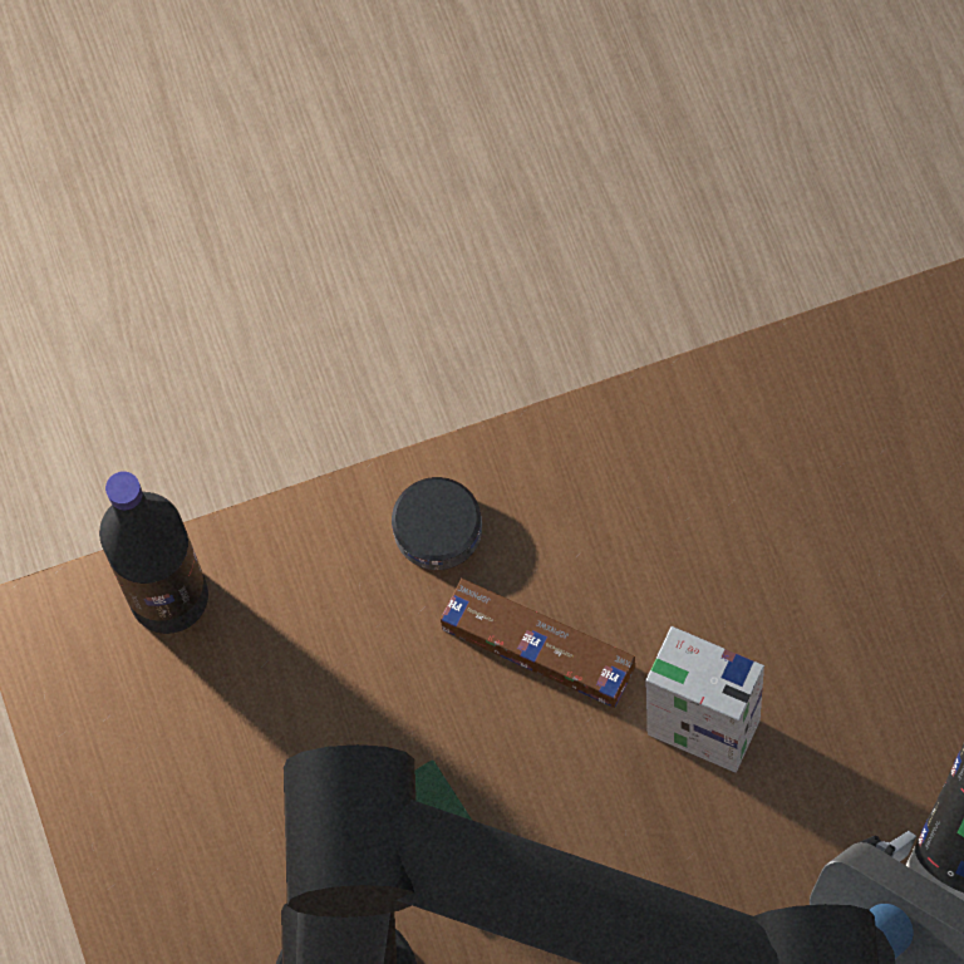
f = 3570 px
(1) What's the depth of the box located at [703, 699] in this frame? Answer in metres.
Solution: 3.18m
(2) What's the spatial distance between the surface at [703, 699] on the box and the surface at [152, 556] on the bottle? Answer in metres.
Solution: 0.51m
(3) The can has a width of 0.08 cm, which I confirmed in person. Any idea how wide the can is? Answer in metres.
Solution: About 0.08m, going by the photo. Is 0.08 cm a typo?
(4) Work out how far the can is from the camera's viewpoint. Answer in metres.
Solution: 3.39m
